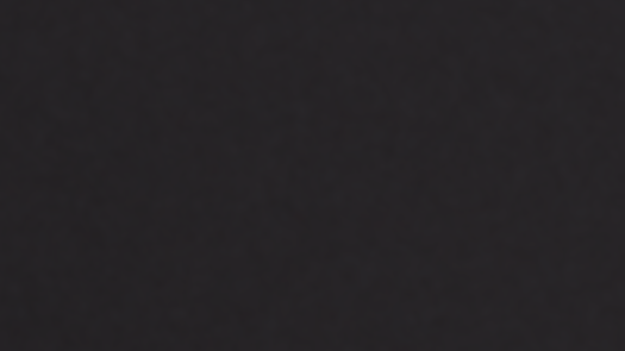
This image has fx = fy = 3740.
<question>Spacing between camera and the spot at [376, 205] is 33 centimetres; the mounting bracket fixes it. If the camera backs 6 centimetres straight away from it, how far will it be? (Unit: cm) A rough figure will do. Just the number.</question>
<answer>39</answer>
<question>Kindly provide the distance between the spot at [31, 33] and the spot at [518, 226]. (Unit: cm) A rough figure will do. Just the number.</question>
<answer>5</answer>
